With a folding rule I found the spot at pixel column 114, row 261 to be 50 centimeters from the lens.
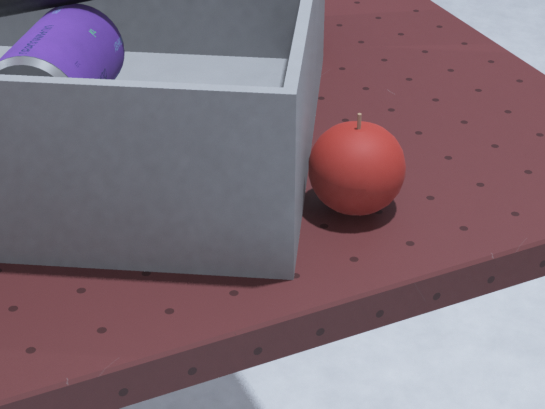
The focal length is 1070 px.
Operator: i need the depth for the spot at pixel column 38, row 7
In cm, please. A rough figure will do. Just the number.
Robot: 59
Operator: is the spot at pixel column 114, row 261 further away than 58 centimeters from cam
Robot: No
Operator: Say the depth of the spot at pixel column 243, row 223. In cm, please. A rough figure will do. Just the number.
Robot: 48
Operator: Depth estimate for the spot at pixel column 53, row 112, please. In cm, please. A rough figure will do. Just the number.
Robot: 46
